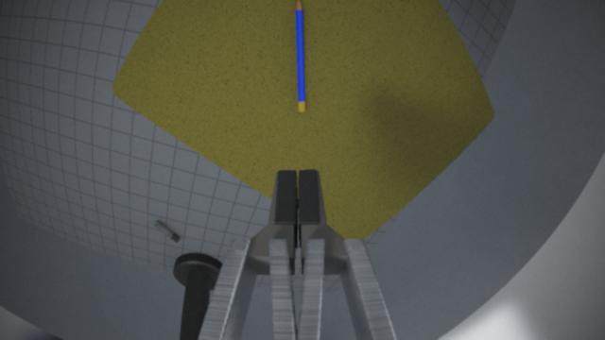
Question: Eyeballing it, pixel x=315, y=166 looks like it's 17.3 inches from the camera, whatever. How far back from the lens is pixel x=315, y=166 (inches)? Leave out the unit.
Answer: 12.5

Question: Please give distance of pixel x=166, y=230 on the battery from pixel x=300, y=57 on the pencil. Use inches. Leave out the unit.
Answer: 11.5

